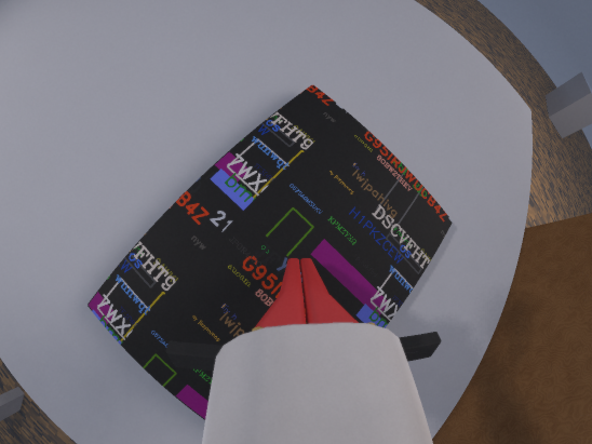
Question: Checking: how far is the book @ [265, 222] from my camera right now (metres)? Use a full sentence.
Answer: The z-distance from the camera to the book @ [265, 222] is 0.148 m.

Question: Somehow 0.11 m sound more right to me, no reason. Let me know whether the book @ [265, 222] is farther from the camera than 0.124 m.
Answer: Yes.

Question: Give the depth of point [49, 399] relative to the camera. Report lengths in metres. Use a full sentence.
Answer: Relative to the camera, point [49, 399] sits at a depth of 0.098 m.

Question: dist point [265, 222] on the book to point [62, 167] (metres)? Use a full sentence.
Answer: The distance from point [265, 222] on the book to point [62, 167] is 0.172 m.

